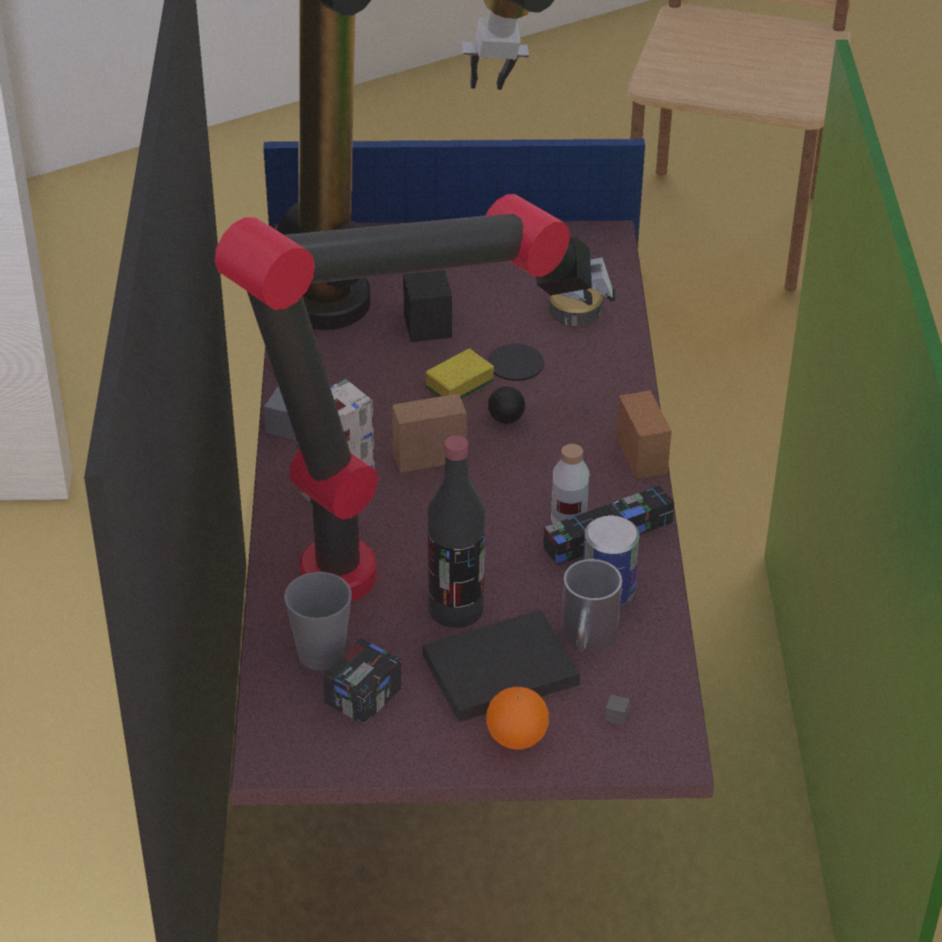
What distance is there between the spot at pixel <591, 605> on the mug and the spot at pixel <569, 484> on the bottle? 0.24m.
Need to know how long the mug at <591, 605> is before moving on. 0.12m.
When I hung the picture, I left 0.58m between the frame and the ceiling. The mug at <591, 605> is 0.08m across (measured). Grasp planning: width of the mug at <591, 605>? 0.08m.
